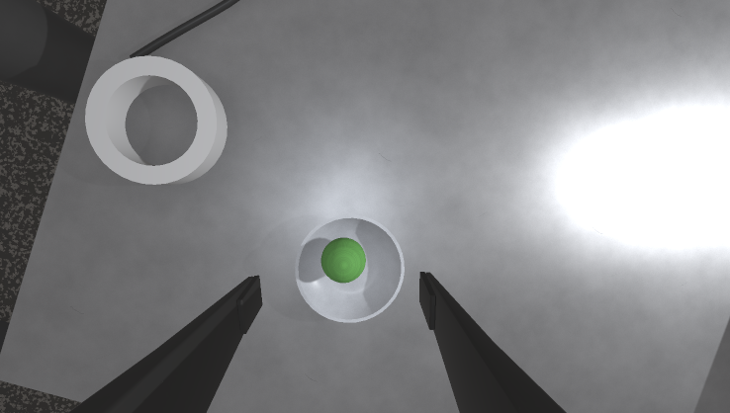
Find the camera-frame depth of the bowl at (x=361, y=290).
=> 299 millimeters
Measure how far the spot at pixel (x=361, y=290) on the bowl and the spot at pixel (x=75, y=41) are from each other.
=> 411 millimeters
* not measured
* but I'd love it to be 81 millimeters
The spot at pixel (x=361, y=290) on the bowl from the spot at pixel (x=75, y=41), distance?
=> 411 millimeters
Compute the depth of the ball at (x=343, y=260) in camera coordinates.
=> 255 millimeters
